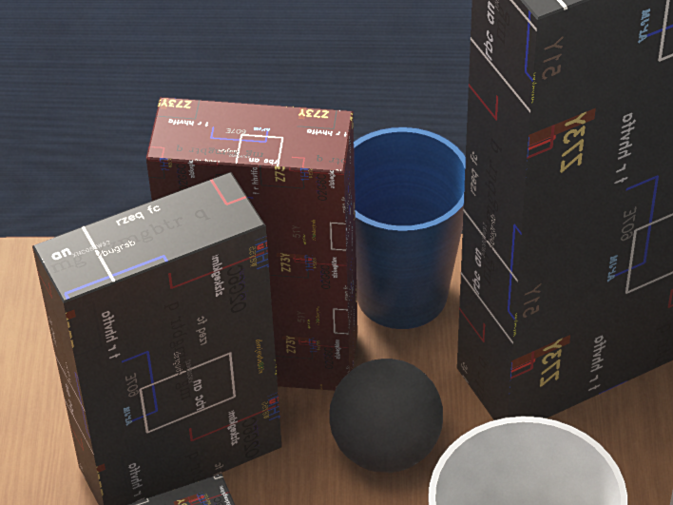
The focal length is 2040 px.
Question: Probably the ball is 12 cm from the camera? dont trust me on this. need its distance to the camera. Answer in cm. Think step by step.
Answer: Actual size ≈ 5.5 cm
Edges: (329, 415), (442, 415)
Apparent size = 442 - 329 = 113 px
Distance from the camera = focal length * actual size / apparent size = 2040 * 5.5 / 113 = 99.3 cm
